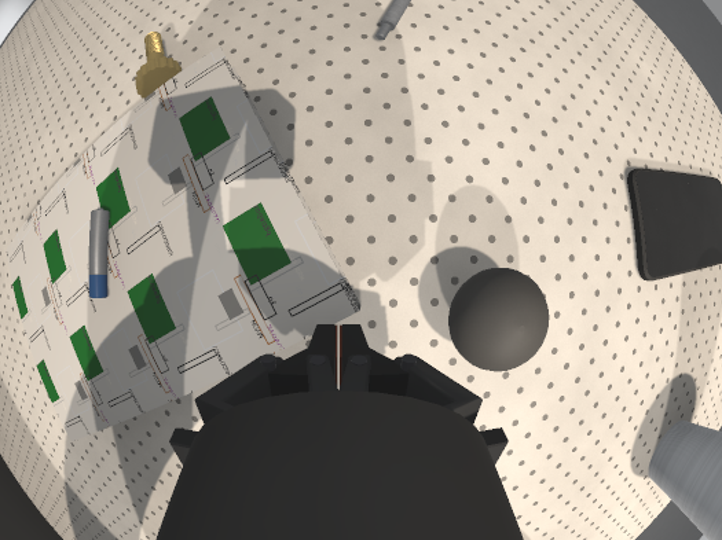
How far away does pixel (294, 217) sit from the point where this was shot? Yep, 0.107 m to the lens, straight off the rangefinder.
0.107 m.
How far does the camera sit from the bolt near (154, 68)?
Approximately 0.103 m.
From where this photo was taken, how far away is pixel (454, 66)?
Approximately 0.124 m.
